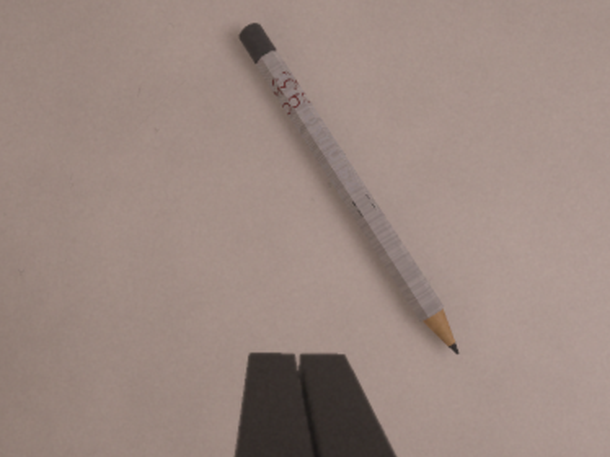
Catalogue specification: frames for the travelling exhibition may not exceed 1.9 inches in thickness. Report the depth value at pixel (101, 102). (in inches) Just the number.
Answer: 9.3
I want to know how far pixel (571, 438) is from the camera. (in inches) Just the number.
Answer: 8.8
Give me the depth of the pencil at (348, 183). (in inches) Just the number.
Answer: 8.8
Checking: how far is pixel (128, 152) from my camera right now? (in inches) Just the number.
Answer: 9.2
